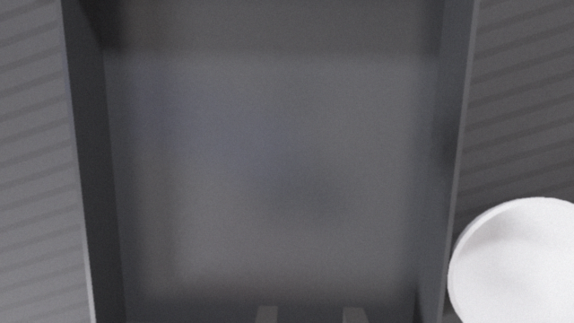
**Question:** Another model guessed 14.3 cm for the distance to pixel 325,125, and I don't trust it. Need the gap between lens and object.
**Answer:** 19.9 cm

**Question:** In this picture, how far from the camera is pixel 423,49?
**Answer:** 18.9 cm

